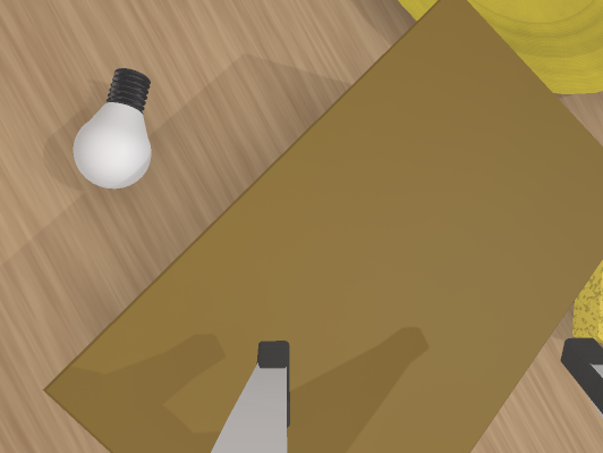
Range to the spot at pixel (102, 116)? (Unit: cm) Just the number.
21.6
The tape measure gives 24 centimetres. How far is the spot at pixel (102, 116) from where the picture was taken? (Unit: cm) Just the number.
24
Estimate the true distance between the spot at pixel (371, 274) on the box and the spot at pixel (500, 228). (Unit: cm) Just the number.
5.7
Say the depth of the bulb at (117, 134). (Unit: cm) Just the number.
23.5
